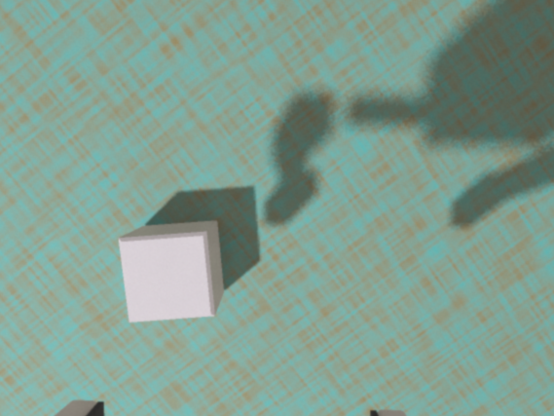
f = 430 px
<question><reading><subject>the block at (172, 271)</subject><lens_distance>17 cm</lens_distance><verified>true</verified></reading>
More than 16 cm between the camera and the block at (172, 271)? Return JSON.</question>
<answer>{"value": true}</answer>
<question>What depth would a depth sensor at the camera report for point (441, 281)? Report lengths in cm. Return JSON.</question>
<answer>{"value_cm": 21}</answer>
